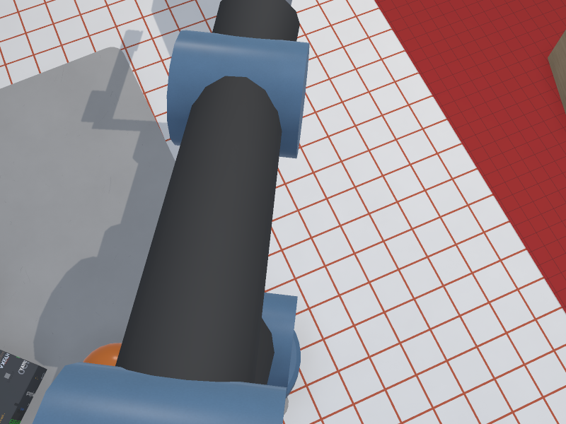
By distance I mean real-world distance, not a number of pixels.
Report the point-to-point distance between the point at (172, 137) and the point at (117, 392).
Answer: That's roughly 241 mm.
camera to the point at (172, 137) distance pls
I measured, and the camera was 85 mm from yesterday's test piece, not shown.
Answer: That's 457 mm.
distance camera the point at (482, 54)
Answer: It's roughly 1888 mm from the lens.
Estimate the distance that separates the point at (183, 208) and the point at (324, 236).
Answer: Approximately 373 mm.
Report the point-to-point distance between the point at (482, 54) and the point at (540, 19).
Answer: Looks like 222 mm.
